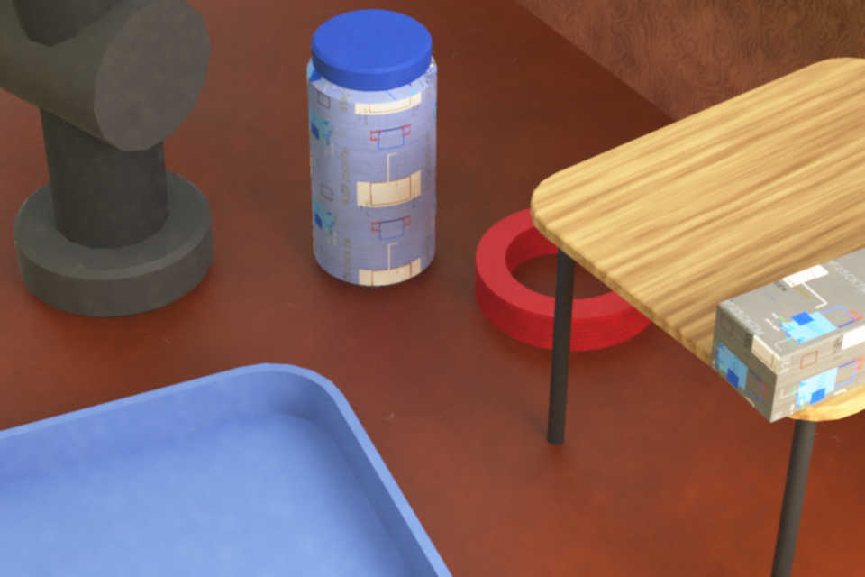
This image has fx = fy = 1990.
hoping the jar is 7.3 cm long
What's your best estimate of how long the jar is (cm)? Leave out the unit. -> 16.3
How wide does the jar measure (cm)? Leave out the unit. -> 7.2
